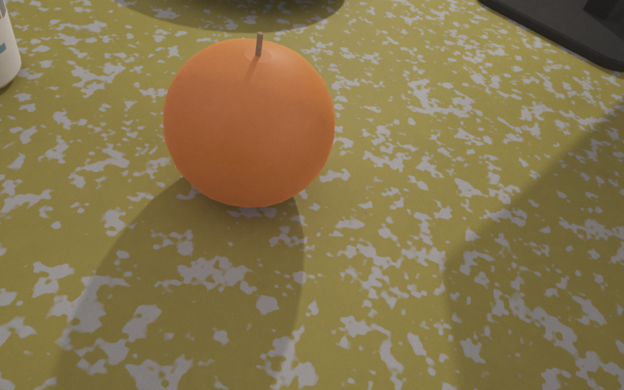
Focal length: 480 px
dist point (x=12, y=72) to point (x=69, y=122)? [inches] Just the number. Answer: 1.9
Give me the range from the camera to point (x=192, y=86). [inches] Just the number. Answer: 7.9
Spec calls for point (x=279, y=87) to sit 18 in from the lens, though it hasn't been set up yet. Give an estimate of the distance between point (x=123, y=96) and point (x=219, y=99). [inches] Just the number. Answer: 4.9
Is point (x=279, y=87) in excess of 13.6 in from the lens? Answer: No
